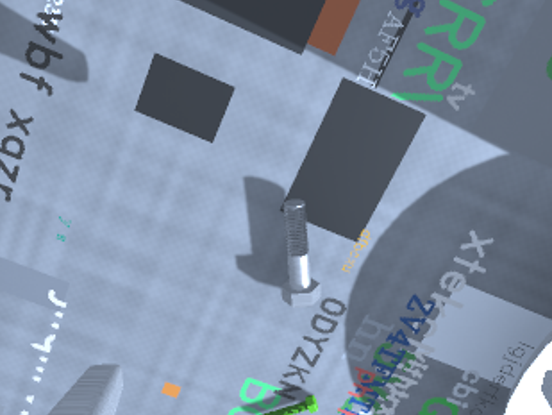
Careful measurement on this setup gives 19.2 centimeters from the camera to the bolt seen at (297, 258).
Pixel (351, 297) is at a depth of 20.8 centimeters.
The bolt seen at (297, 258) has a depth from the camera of 19.2 centimeters.
